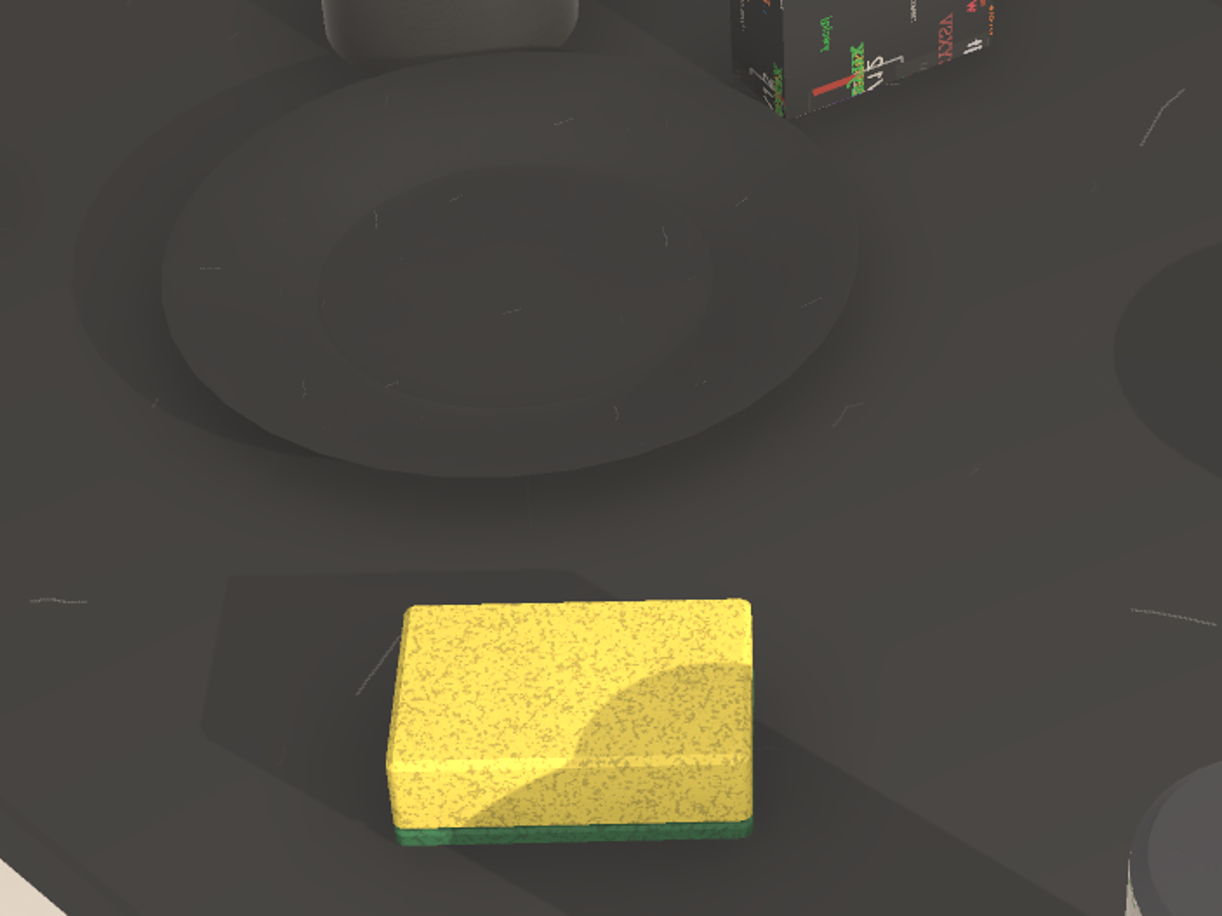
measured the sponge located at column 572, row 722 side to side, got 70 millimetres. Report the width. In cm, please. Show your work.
True span ≈ 7.0 cm (your figure)
So the width is 7.0 cm.
